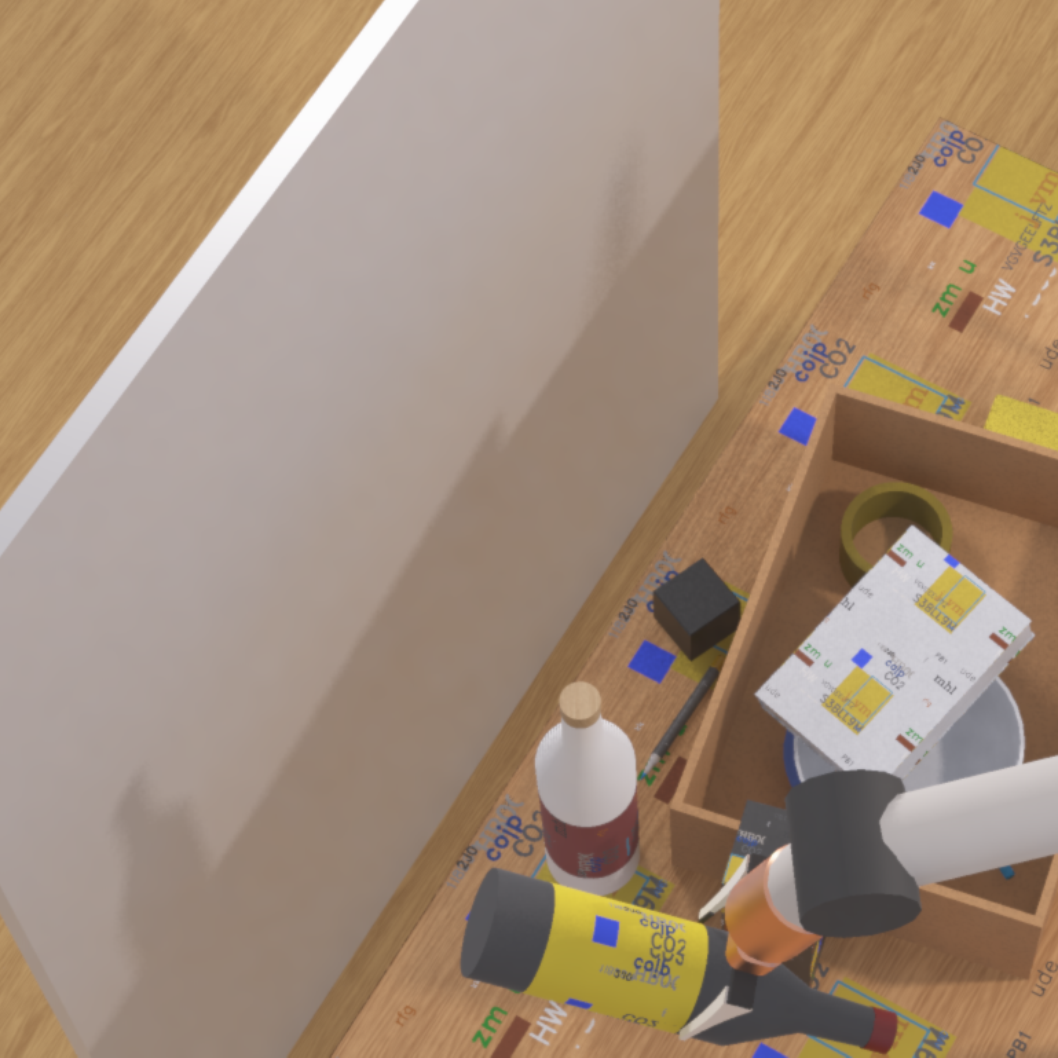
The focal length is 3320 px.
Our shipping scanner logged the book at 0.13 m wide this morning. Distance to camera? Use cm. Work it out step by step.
Actual size = 13.0 cm, as given
Edges: (835, 608), (957, 719)
Size in the image = √((957 - 835)² + (719 - 608)²) = 165 px
Distance from the camera = focal length · actual size / size in the image = 3320 · 13.0 / 165 = 261.6 cm
